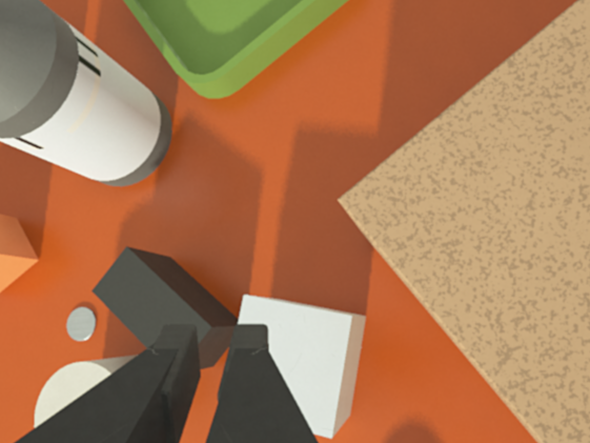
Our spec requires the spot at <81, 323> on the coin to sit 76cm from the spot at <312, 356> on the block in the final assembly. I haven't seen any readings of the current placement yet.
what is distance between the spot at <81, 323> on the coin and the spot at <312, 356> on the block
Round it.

I'd say 17cm.

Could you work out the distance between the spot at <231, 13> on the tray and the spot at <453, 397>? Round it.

I get 27cm.

